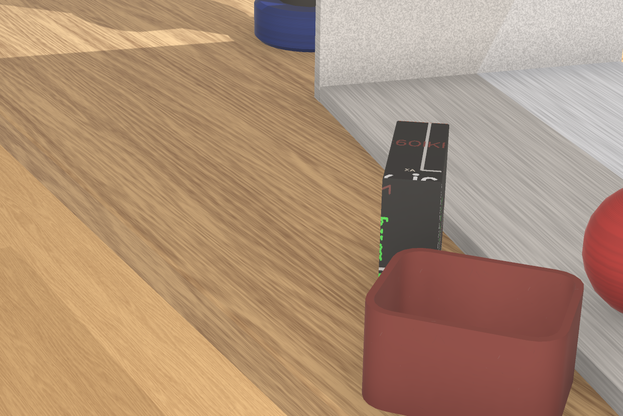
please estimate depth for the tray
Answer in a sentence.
The camera depth at the tray is 21 in.

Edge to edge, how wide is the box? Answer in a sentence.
The physical width of the box comes out to 1.2 in.

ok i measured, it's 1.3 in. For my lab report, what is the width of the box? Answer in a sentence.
For the box, the width is 1.3 in.

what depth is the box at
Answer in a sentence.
The camera sees the box at a depth of 26 in.

